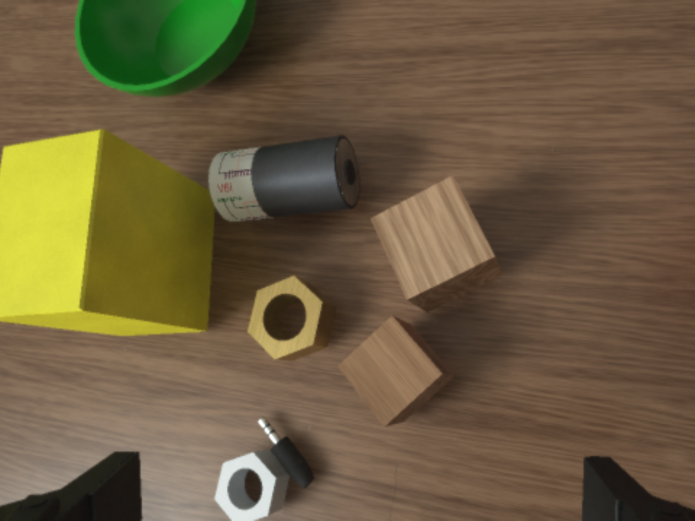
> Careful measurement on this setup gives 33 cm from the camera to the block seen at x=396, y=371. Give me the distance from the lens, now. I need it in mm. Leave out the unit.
330
